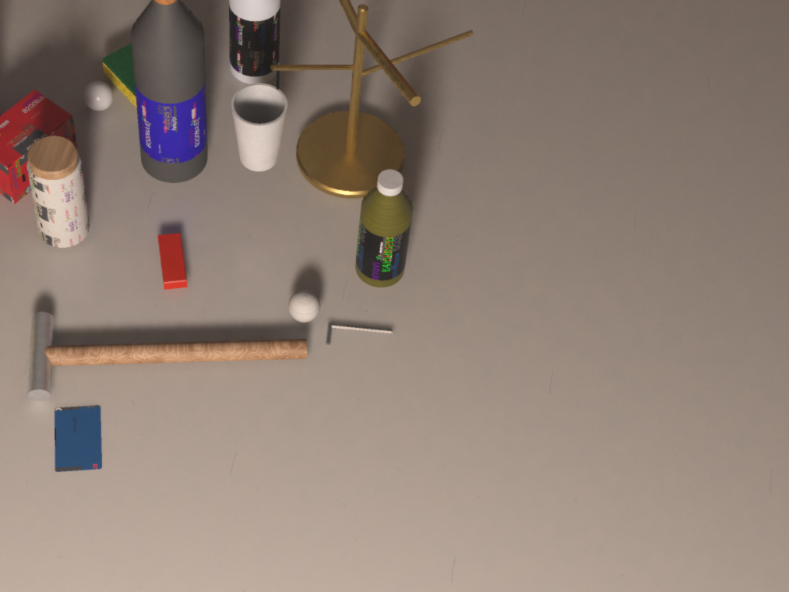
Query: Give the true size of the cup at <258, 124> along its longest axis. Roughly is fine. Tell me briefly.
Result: Roughly 11 cm.
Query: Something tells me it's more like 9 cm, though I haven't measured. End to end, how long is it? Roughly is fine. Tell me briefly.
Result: I'd say 11 cm.
